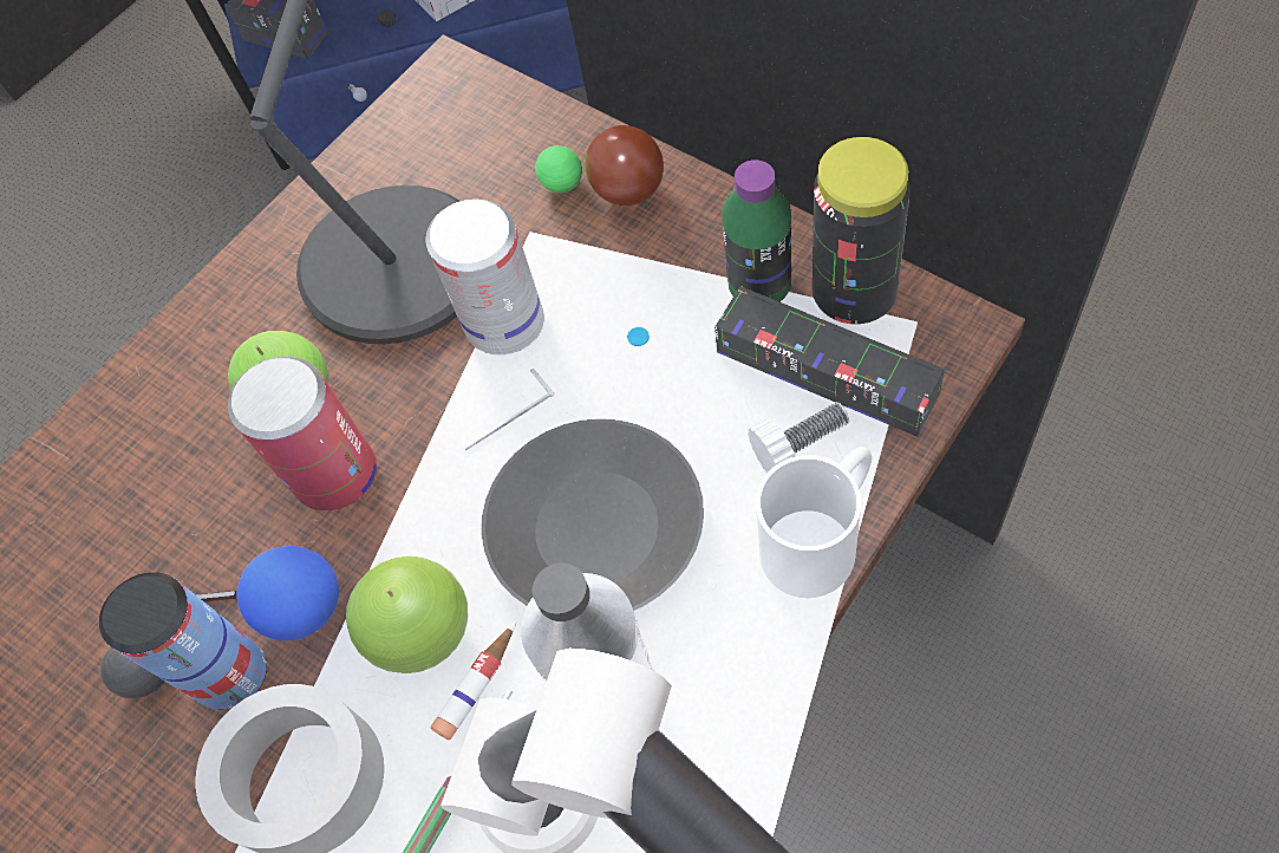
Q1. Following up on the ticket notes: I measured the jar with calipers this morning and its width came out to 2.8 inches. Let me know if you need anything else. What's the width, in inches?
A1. 2.8

